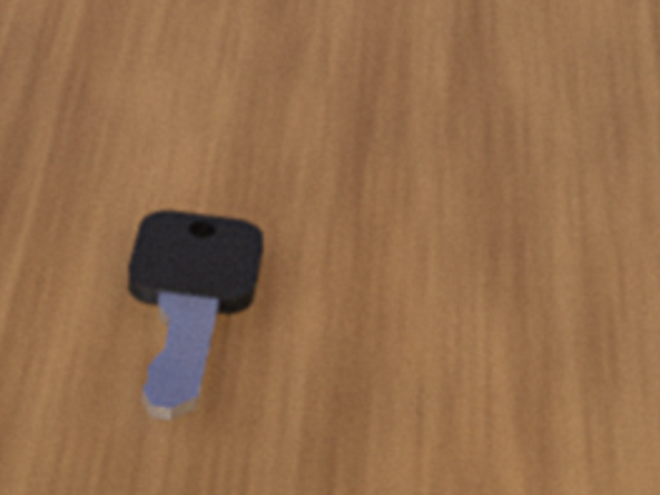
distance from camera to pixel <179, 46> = 36 cm
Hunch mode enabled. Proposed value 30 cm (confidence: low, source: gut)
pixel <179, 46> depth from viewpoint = 36 cm
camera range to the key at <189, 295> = 31 cm
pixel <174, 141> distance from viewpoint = 34 cm
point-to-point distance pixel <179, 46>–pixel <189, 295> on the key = 7 cm
